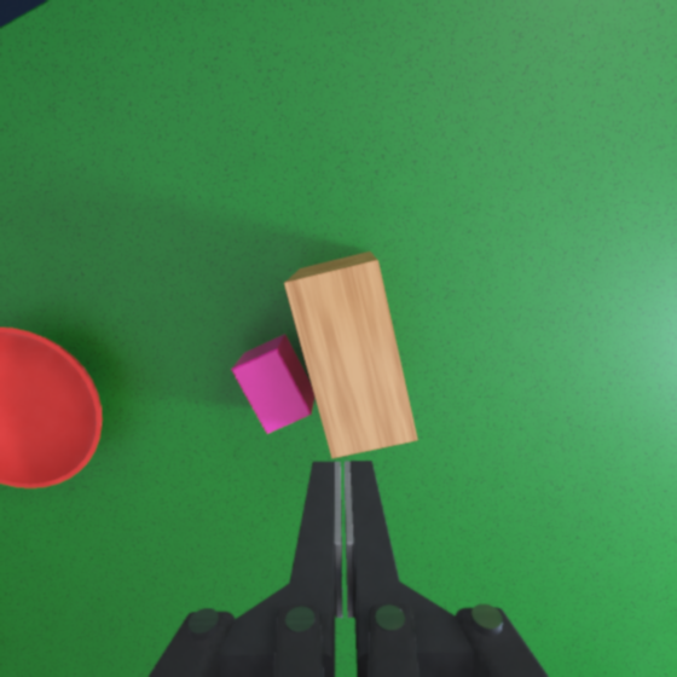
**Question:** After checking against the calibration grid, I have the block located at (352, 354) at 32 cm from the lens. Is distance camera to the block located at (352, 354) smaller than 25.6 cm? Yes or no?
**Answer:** No.

